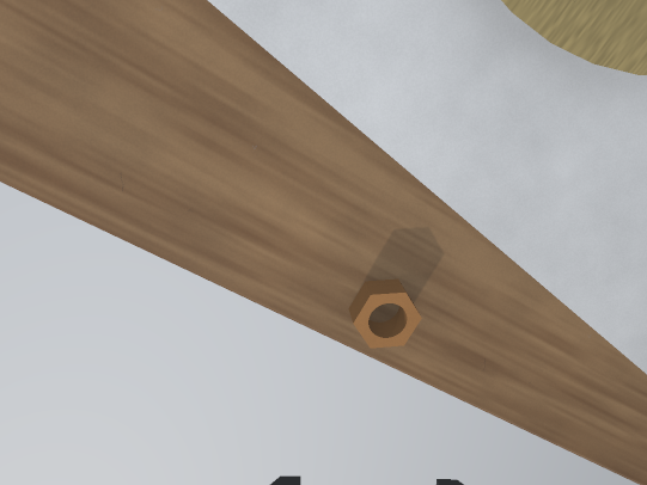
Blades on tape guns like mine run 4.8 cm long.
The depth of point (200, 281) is 120.2 cm.
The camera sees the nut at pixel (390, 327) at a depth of 23.8 cm.
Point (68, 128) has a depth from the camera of 20 cm.
